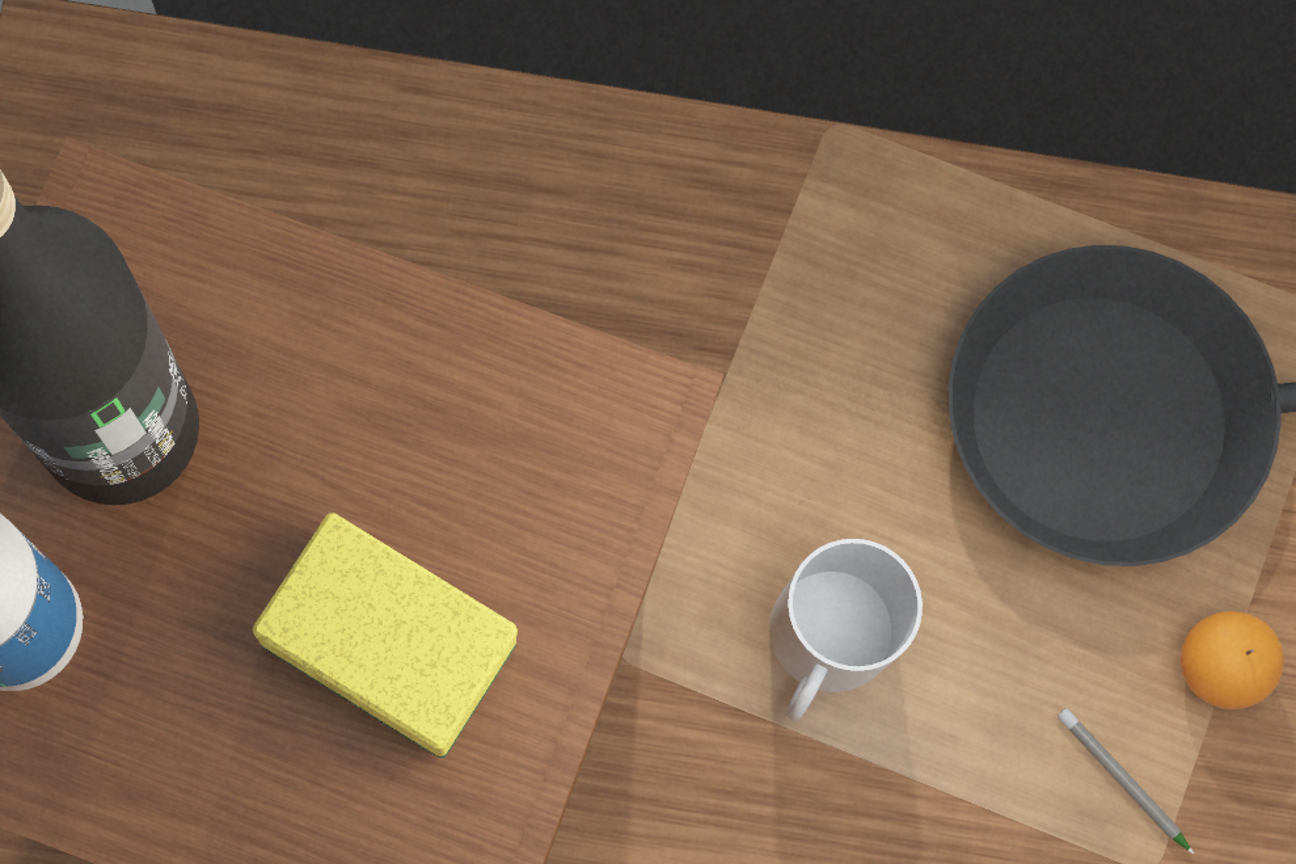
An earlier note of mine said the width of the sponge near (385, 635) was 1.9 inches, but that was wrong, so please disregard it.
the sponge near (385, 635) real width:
2.6 inches
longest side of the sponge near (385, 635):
4 inches
